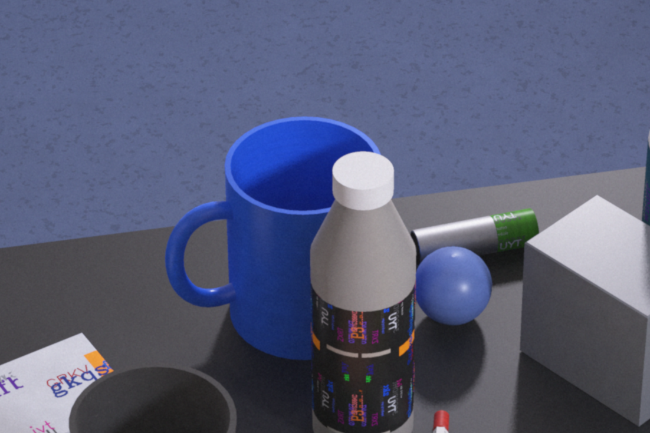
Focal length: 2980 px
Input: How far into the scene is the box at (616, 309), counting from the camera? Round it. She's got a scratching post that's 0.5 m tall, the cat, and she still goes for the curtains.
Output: 1.5 m
